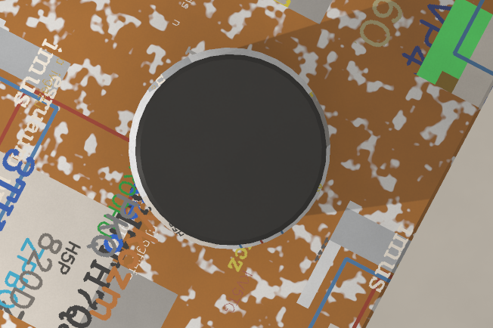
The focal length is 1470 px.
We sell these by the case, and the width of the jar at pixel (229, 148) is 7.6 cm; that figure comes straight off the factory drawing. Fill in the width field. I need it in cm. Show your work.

True size = 7.6 cm (as stated)
So the width is 7.6 cm.
